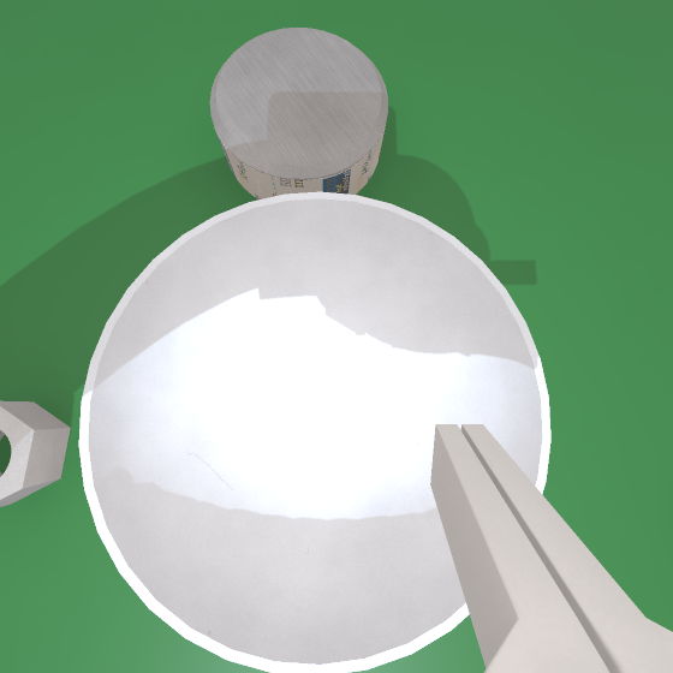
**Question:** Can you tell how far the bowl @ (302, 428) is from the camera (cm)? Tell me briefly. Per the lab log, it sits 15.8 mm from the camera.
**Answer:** That 15.8 mm doesn't fit this picture. I'd estimate 15.8 cm.

